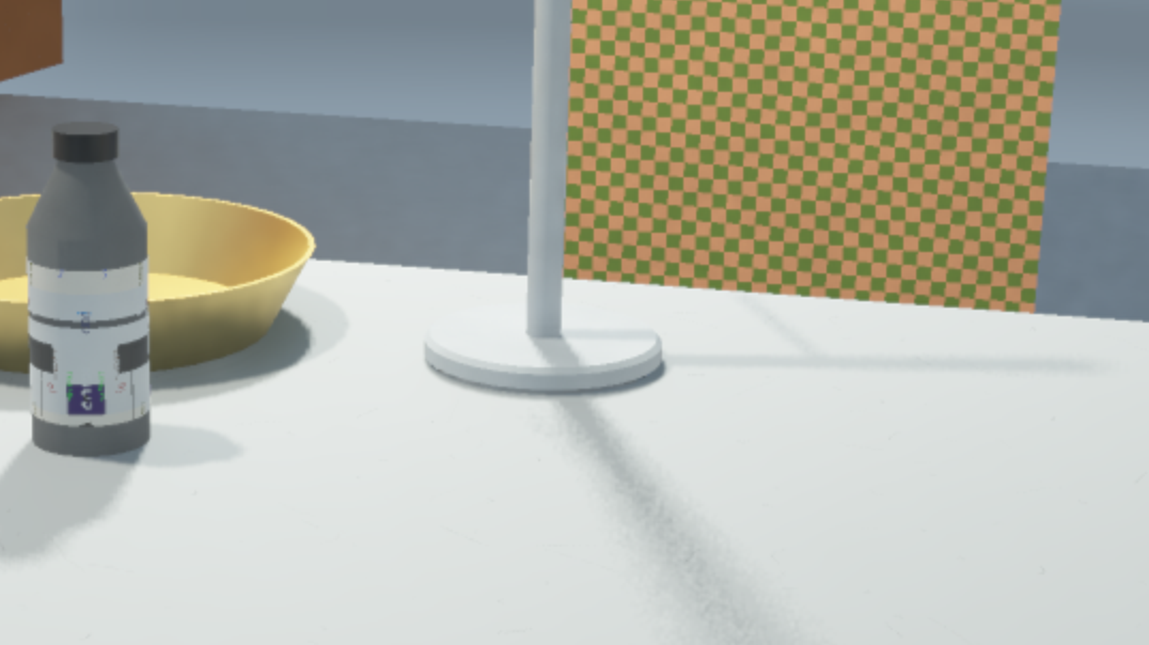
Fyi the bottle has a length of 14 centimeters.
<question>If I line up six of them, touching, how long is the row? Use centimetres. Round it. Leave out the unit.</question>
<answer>84</answer>
